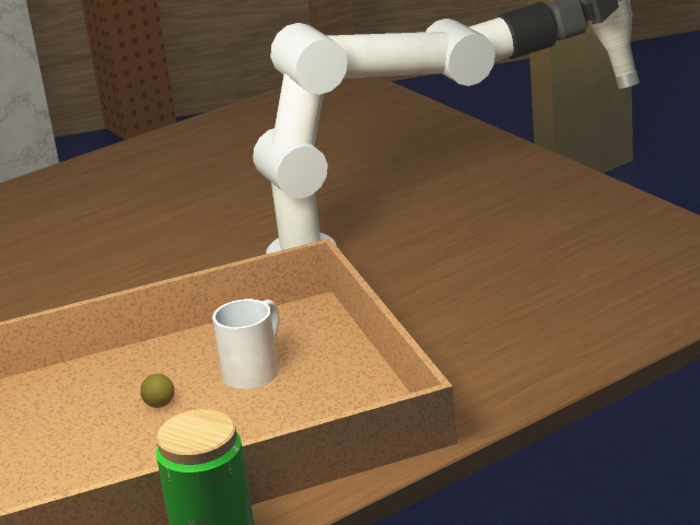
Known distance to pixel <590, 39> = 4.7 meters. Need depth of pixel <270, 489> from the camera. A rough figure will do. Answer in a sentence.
It's 2 meters away.
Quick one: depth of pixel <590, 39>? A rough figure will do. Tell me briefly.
From what you told me, 4.7 meters.
